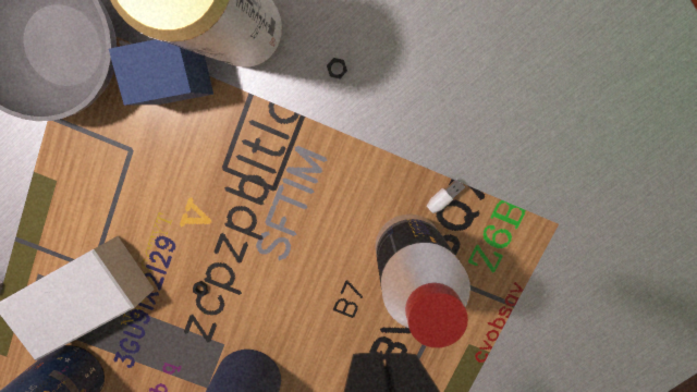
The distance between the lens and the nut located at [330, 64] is 30.2 cm.
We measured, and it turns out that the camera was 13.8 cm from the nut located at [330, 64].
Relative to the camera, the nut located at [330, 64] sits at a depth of 13.8 cm.
